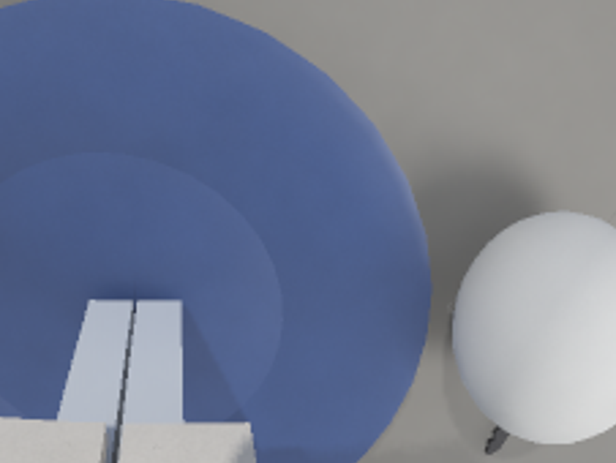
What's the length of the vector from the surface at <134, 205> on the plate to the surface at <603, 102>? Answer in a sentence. The distance from the surface at <134, 205> on the plate to the surface at <603, 102> is 13.3 centimeters.
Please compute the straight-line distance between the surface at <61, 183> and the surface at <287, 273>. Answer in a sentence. As the crow flies, the surface at <61, 183> to the surface at <287, 273> is 5.9 centimeters.
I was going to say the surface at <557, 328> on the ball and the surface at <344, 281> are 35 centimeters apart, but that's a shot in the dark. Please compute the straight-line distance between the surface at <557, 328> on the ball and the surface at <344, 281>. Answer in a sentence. Going straight from the surface at <557, 328> on the ball to the surface at <344, 281> covers 5.1 centimeters.
